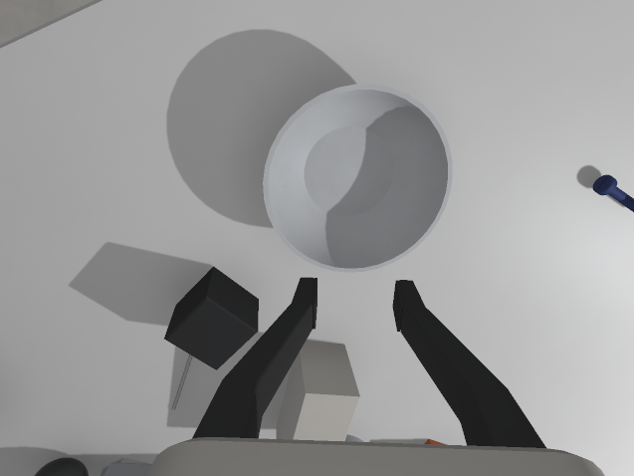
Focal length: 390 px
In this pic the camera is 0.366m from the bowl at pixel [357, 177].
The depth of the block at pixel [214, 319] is 0.346m.
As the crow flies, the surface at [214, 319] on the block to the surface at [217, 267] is 0.062m.
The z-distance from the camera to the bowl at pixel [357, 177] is 0.366m.
